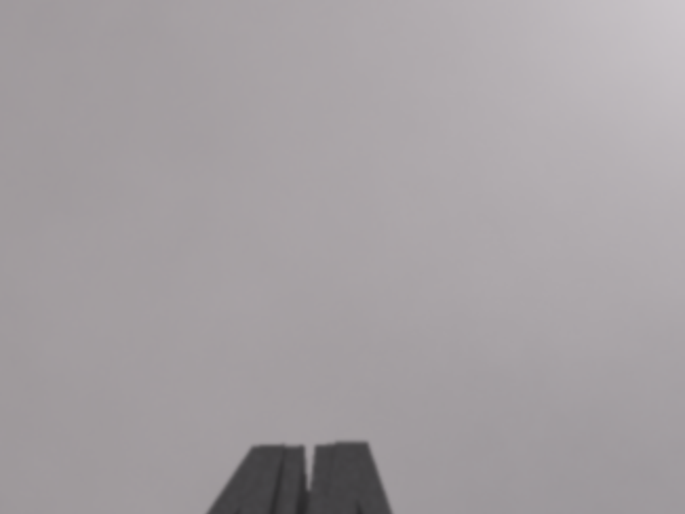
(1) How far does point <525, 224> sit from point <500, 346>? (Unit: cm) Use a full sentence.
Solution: The distance from point <500, 346> to point <525, 224> is 2.4cm.
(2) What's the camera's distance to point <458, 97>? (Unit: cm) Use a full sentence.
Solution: Point <458, 97> has a depth from the camera of 20.7cm.
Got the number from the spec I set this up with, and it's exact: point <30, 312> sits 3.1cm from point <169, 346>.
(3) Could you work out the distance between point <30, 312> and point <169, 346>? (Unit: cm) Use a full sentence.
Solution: From point <30, 312> to point <169, 346> it is 3.1cm.
